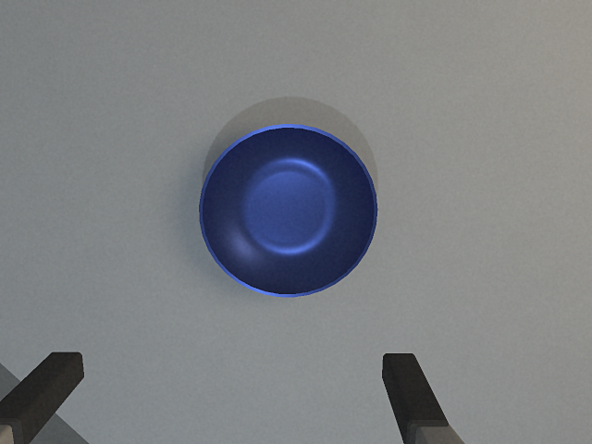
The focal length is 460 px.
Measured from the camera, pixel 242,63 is 0.394m away.
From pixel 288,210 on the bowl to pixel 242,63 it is 0.134m.
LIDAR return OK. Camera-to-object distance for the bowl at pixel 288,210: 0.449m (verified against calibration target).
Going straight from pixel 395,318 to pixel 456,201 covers 0.137m.
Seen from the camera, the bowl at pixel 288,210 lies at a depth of 0.449m.
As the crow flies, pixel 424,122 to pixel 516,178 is 0.11m.
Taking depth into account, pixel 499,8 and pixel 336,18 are 0.146m apart.
